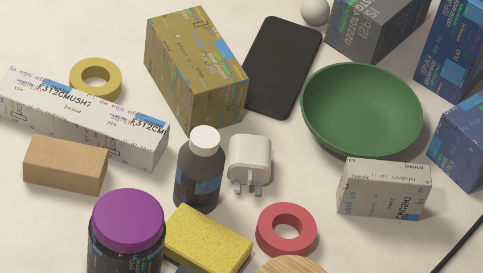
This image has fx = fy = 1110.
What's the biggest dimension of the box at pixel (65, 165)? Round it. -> approx. 8 cm
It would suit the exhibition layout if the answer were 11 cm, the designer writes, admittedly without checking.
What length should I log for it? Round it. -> approx. 8 cm
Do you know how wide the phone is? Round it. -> approx. 7 cm
